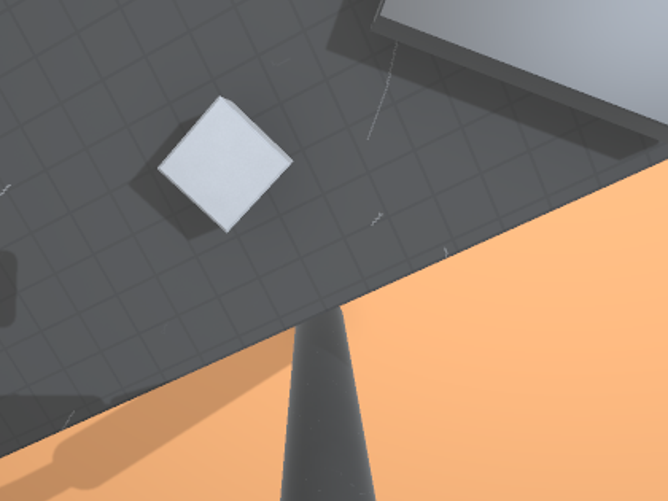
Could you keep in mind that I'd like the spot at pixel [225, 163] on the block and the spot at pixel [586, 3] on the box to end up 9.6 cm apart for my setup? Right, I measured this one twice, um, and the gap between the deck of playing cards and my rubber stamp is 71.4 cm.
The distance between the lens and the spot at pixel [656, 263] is 106.3 cm.
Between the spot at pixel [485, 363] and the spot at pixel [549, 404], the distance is 15.1 cm.
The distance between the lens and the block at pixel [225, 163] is 20.5 cm.
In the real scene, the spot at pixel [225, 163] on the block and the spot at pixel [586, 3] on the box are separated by 13.7 cm, point to point.
